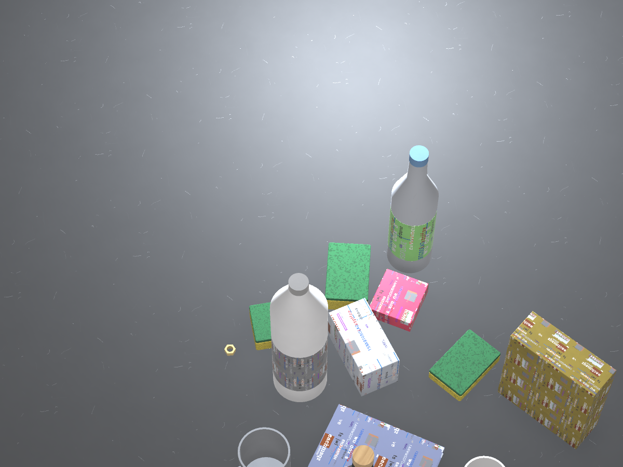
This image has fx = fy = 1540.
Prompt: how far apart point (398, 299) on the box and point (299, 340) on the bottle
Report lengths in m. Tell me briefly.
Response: Looks like 0.3 m.

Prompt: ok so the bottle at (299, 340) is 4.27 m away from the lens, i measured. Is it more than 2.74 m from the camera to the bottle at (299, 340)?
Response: Yes

